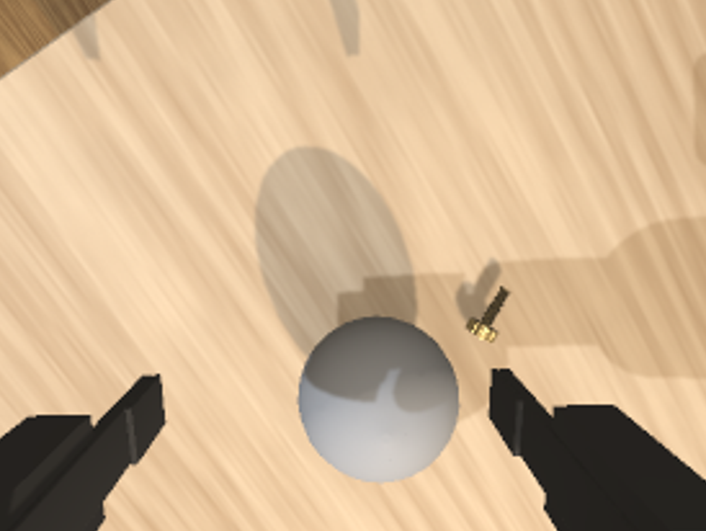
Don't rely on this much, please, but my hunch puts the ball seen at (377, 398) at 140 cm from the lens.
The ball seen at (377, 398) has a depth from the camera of 16 cm.
